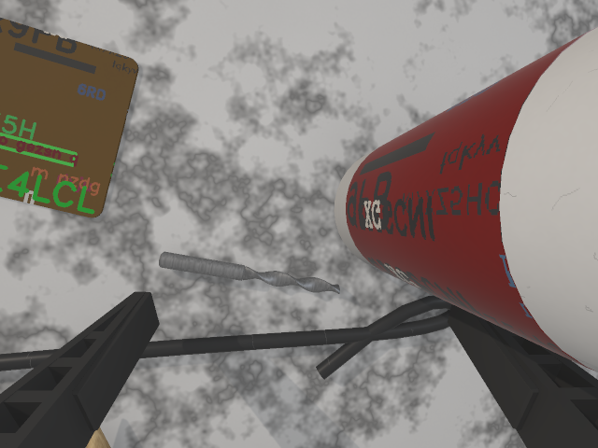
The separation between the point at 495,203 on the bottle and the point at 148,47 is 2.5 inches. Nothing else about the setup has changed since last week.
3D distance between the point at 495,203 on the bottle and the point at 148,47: 2.5 inches
